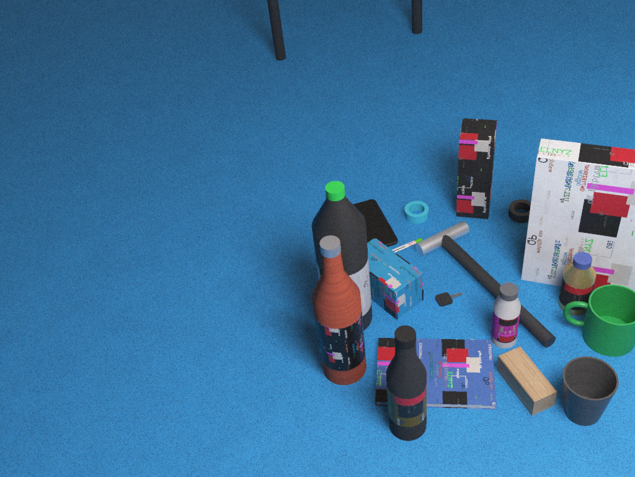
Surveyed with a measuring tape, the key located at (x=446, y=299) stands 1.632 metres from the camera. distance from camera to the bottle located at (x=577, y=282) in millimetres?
1510 mm
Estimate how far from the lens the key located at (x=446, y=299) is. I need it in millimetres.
1632 mm
